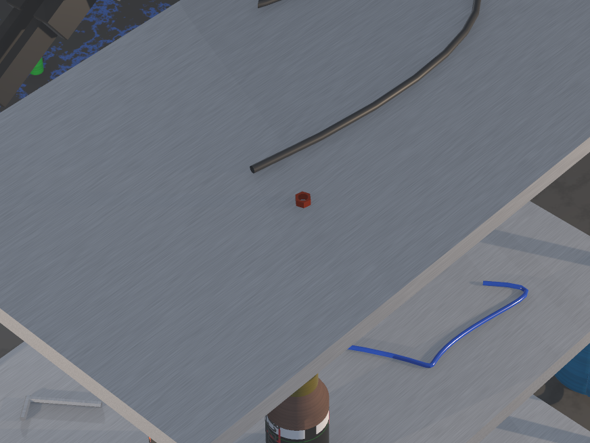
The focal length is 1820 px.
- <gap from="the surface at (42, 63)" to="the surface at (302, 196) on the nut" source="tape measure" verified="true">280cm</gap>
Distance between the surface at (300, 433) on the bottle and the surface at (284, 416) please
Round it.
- 2cm
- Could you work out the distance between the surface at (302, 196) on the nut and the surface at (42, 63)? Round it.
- 280cm
